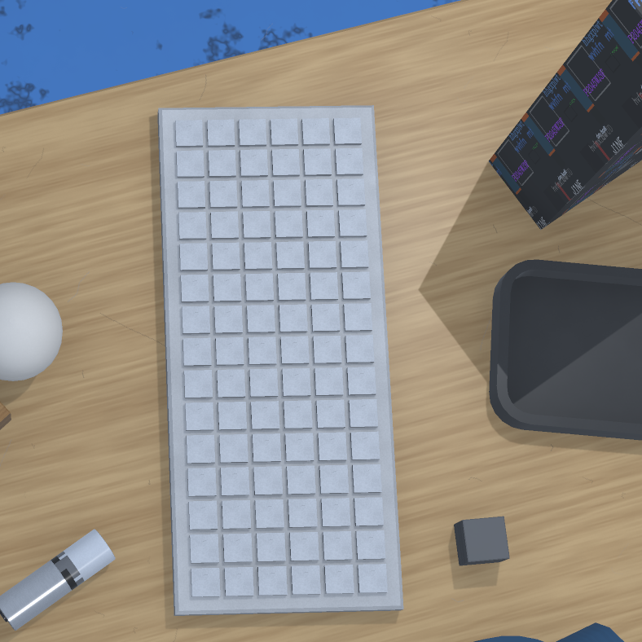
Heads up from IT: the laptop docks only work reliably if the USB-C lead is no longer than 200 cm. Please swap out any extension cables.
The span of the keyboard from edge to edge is 13 cm.
